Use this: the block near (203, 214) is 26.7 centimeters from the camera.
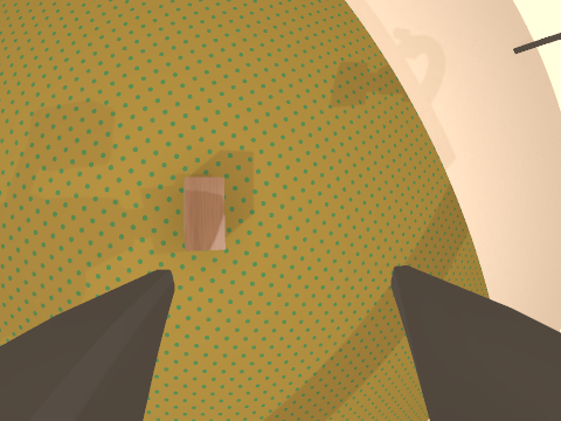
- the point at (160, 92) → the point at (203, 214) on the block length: 14.9 centimeters
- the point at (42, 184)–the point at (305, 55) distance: 35.7 centimeters
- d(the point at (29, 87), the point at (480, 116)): 299 centimeters
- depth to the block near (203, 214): 26.7 centimeters
